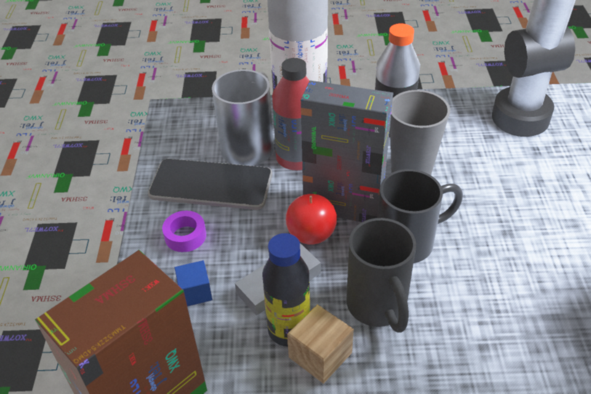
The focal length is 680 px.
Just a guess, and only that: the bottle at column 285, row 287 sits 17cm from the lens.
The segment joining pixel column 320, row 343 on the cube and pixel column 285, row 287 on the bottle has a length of 6.9cm.
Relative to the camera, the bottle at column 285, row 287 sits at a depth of 64.4cm.
